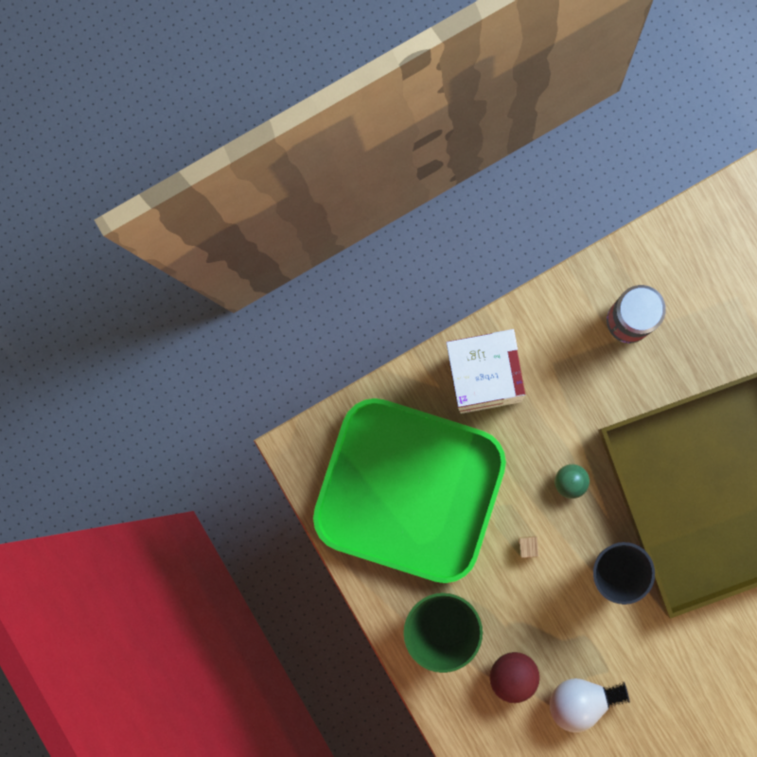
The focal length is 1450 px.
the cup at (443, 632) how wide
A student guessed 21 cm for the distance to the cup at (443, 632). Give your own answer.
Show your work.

Distance from the camera ≈ 160.4 cm
Endpoints: (403, 633), (482, 633)
Size in pixels = 482 − 403 = 79 px
Physical size = distance from the camera × size in pixels ÷ focal length = 160.4 × 79 ÷ 1450 = 8.7 cm
